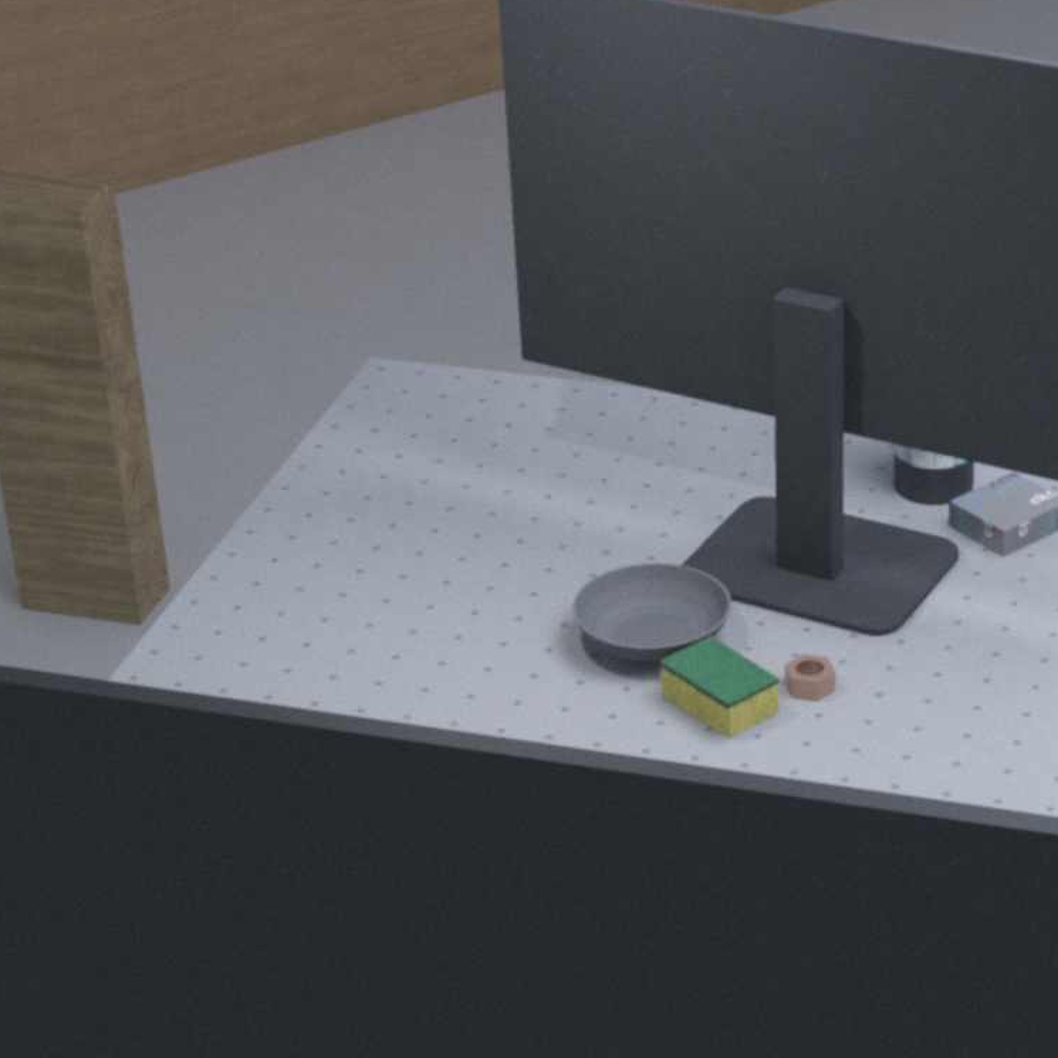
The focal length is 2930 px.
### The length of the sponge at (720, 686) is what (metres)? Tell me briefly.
Somewhere around 0.1 m.

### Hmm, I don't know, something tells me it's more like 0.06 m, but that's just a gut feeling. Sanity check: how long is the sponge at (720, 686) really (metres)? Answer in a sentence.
That's around 0.1 m.

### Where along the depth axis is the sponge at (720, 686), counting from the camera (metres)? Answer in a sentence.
The sponge at (720, 686) sits about 2.43 m away.

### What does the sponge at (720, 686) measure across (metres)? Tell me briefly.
About 0.07 m across.

